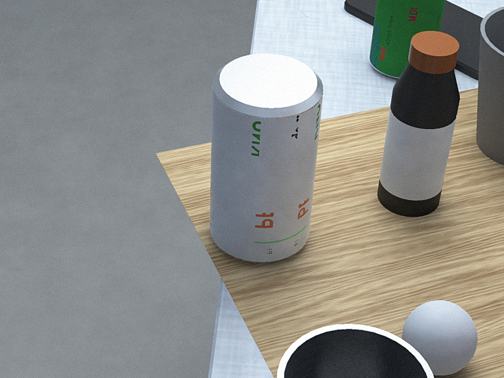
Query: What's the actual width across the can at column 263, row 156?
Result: Around 6.4 cm
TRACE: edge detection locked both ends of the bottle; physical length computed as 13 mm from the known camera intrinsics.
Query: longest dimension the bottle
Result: It looks closer to 13 cm, so I'd double-check that 13 mm.
